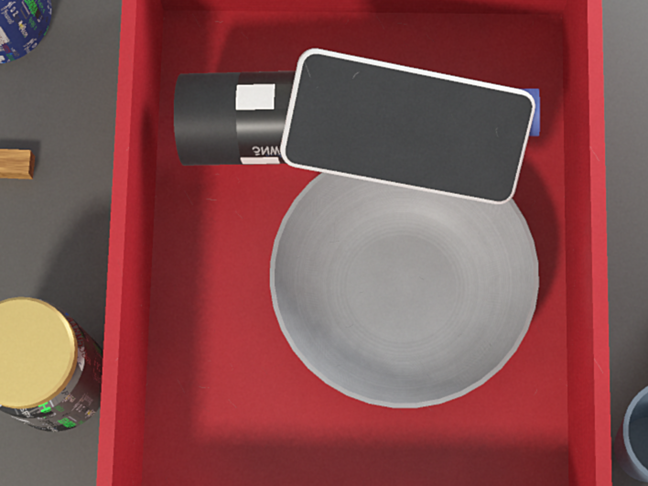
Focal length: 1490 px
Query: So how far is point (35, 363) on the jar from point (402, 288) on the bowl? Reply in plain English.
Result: As the crow flies, point (35, 363) on the jar to point (402, 288) on the bowl is 0.258 m.
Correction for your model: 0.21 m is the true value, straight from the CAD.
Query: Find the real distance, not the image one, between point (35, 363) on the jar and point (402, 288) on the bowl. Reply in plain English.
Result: The distance from point (35, 363) on the jar to point (402, 288) on the bowl is 0.21 m.
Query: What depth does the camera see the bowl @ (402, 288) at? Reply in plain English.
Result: The distance from the camera to the bowl @ (402, 288) is 0.821 m.
